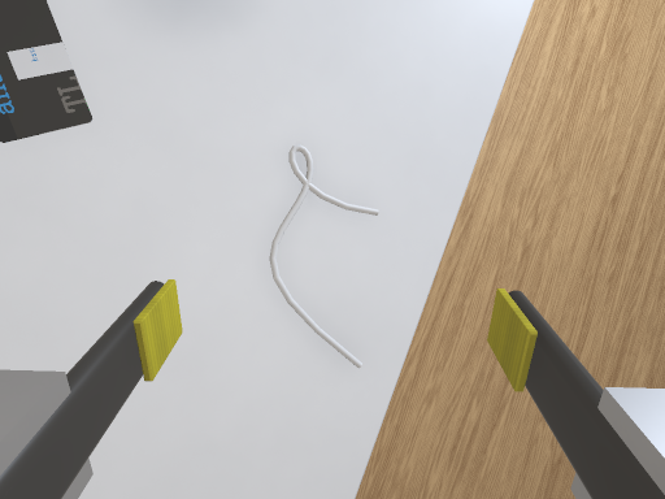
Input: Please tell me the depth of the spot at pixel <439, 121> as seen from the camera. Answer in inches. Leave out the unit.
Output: 13.9
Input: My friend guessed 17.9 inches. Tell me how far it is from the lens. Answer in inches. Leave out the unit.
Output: 13.9
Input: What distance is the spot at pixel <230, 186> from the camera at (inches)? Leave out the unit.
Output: 11.7
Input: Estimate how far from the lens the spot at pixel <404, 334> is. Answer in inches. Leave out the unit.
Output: 13.2
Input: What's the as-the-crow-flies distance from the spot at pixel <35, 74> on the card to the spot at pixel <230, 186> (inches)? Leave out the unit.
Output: 5.3
